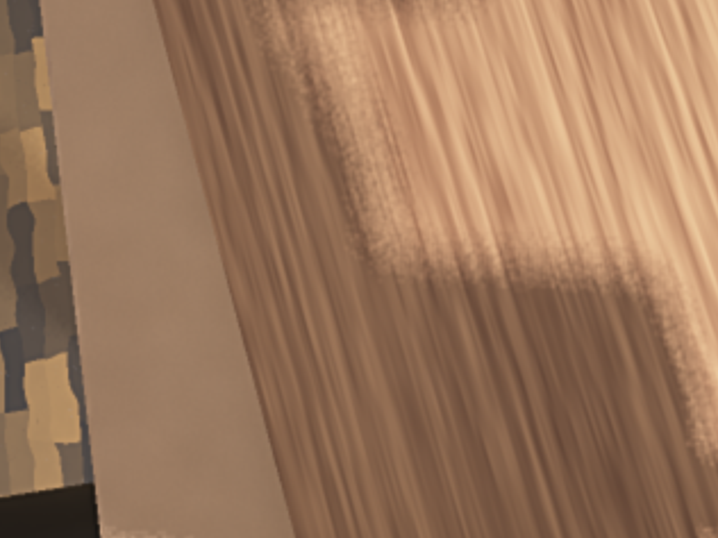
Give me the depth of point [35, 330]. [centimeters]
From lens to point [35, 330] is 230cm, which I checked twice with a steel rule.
The depth is 230cm.
